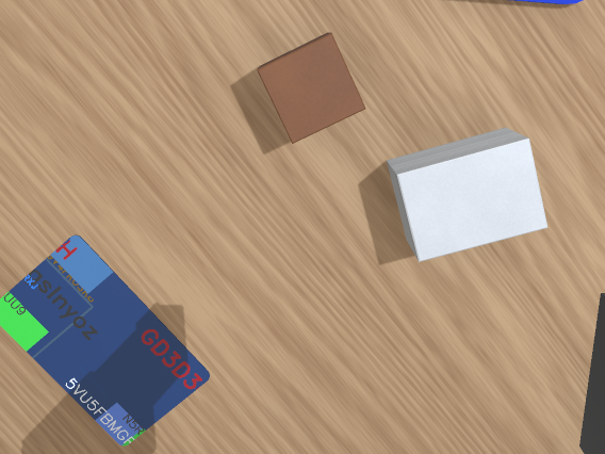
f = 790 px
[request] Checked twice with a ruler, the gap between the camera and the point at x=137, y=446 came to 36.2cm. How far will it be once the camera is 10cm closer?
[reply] 26.2cm
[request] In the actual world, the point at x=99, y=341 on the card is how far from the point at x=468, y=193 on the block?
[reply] 17.2cm
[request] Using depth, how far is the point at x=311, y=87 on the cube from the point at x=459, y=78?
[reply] 6.8cm
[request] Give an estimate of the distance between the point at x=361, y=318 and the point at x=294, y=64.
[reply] 11.9cm
